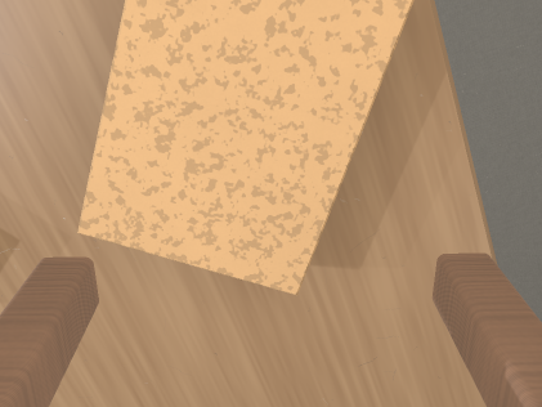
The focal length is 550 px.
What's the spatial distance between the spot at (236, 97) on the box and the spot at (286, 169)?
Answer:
3cm.
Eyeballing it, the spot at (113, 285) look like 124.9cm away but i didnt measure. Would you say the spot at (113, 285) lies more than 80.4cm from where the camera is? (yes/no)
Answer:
No.
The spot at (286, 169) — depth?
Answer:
19.2cm.
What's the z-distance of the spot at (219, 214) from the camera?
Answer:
19.9cm.
